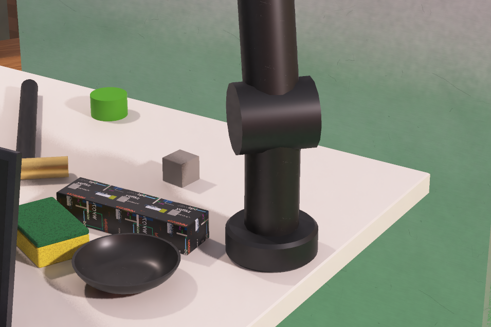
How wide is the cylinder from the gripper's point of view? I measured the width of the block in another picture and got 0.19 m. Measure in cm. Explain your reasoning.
Distance ~ 181.2 cm
Endpoints: (90, 104), (127, 103)
Size in the image = sqrt((127 - 90)**2 + (104 - 103)**2) = 37 px
Focal length ~ 1310 px
Real size = distance * size in the image / focal length = 181.2 * 37 / 1310 = 5.1 cm
